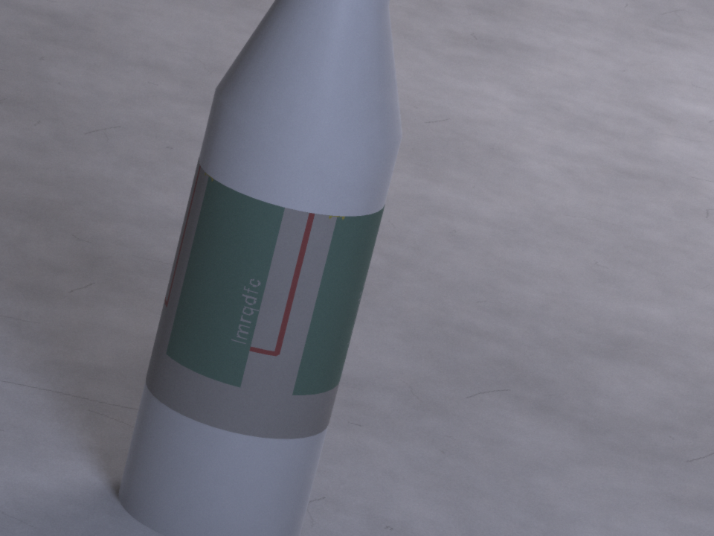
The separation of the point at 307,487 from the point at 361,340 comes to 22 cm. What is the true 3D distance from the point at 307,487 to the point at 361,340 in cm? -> 22
